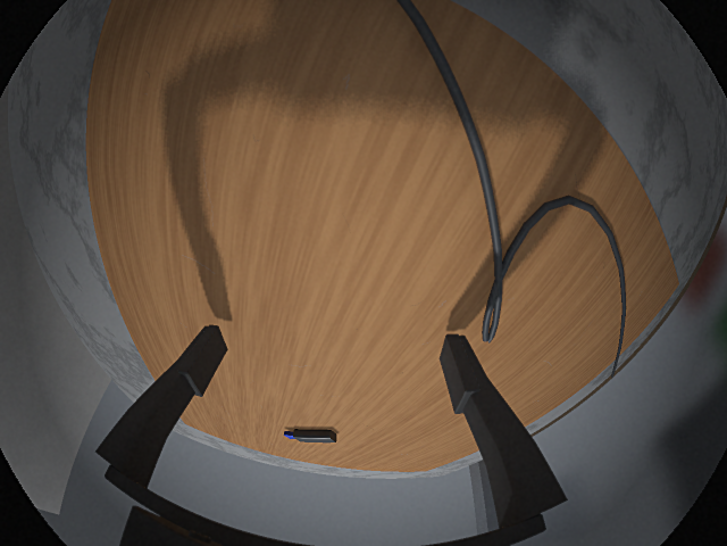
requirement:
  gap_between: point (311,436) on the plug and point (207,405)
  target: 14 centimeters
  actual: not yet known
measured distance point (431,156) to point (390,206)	2 centimeters.
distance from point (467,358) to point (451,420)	13.6 centimeters.
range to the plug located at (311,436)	18.9 centimeters.
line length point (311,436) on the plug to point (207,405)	11 centimeters.
